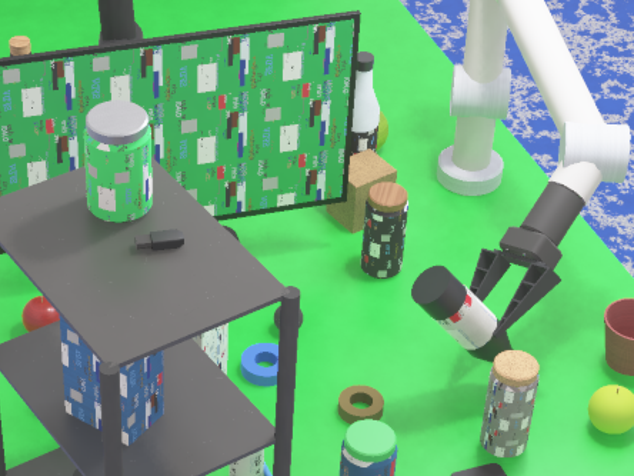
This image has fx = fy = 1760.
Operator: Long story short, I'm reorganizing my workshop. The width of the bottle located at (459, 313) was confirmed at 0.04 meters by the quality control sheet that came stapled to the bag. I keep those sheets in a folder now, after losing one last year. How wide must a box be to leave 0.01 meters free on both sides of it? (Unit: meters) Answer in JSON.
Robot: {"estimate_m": 0.06}
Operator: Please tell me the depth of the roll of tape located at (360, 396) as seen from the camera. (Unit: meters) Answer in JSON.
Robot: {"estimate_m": 1.73}
